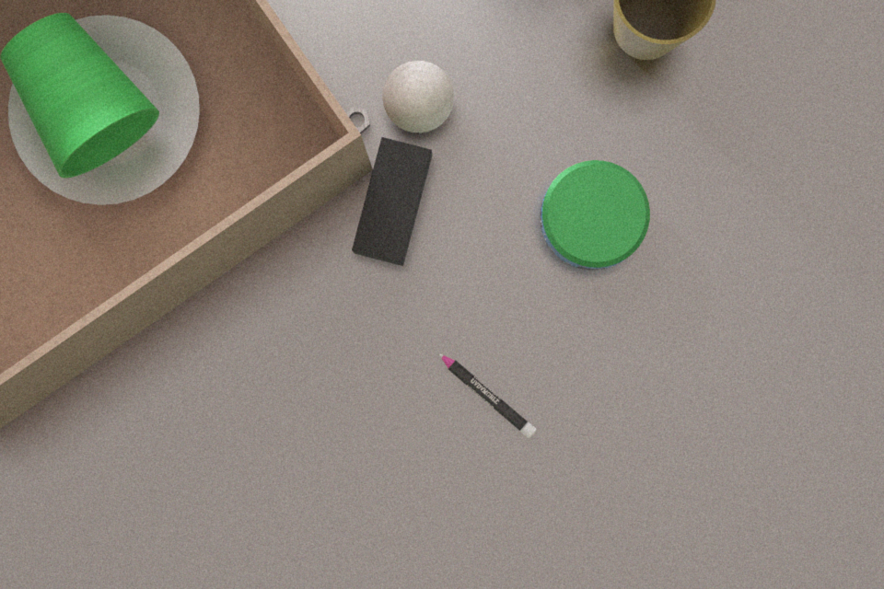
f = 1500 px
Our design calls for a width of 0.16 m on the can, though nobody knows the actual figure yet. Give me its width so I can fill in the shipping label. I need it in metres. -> 0.09
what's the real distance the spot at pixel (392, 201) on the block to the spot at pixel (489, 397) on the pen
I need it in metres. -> 0.17
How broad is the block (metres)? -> 0.04
